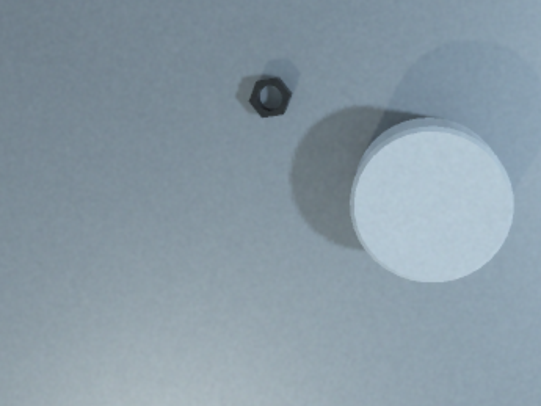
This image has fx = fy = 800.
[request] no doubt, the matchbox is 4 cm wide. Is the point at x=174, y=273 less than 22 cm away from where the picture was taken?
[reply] no
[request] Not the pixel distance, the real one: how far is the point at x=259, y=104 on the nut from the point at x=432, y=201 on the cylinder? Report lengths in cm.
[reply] 7 cm
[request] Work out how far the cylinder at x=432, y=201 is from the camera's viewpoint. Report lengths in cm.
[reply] 25 cm
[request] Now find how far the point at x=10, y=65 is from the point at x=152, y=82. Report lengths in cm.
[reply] 6 cm
